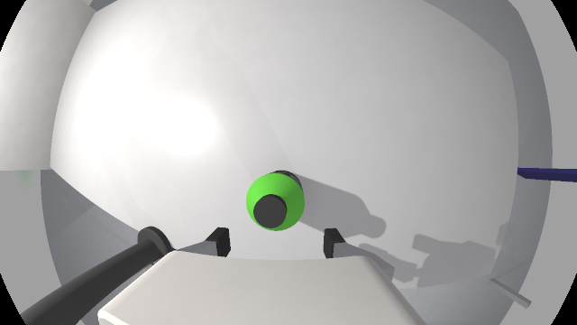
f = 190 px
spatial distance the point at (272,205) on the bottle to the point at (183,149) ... 237 millimeters
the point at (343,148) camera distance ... 301 millimeters
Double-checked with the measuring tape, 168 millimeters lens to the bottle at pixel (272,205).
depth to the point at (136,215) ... 319 millimeters
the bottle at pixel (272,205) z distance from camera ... 168 millimeters
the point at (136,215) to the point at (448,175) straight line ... 663 millimeters
